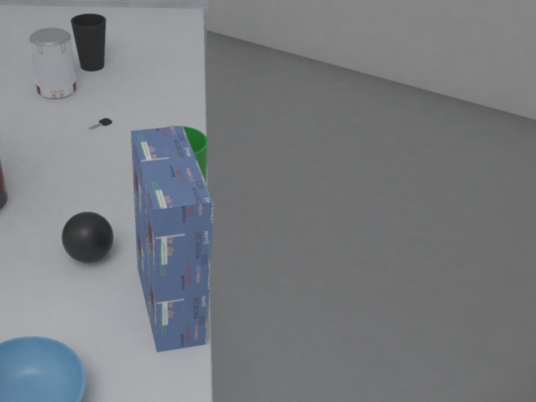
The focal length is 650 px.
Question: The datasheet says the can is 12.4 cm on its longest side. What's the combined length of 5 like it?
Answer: That comes to 62 cm.

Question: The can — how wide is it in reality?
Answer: Width-wise, the can comes in at 7.2 cm.

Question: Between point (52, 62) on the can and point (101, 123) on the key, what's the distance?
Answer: Going straight from point (52, 62) on the can to point (101, 123) on the key covers 14.4 cm.

